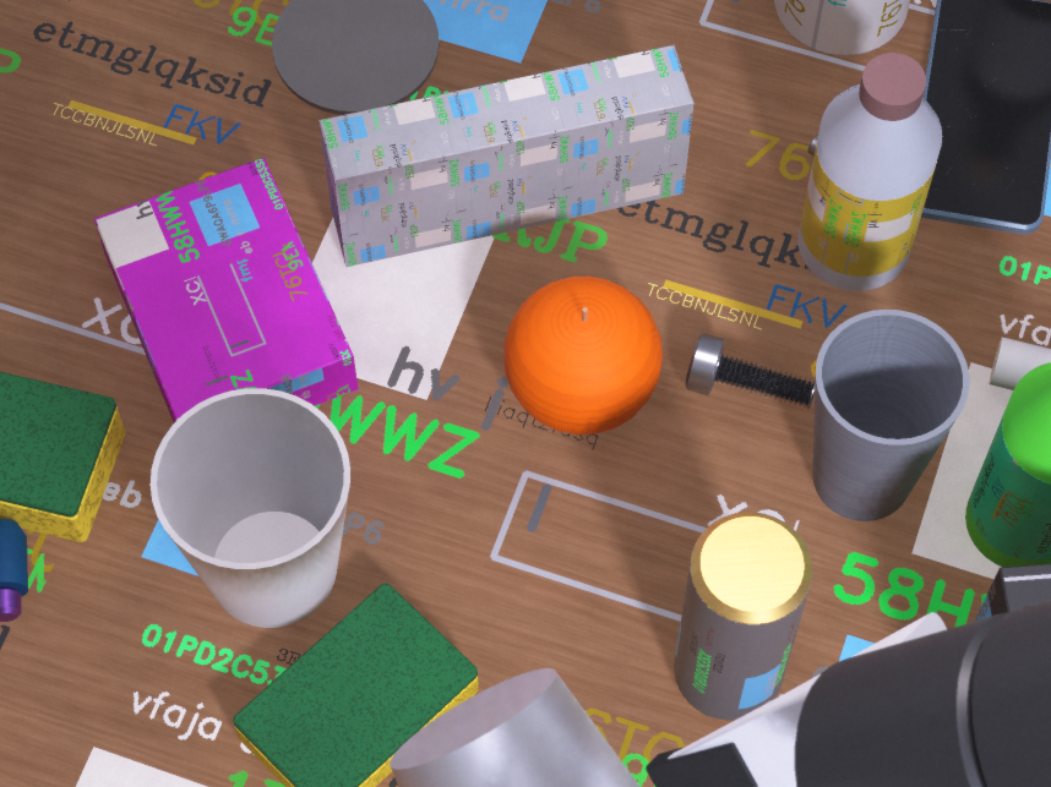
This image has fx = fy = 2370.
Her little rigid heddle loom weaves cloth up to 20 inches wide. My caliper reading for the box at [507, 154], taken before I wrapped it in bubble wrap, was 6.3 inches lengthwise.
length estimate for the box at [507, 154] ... 6.3 inches.
